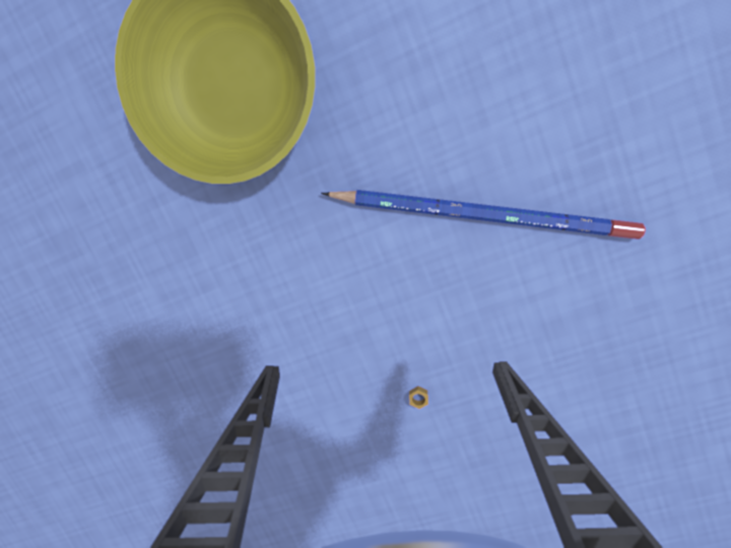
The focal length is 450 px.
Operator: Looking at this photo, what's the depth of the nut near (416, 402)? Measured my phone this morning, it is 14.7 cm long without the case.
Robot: 23.6 cm
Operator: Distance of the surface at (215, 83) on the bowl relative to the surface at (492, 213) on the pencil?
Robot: 14 cm
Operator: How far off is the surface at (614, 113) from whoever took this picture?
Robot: 19.3 cm
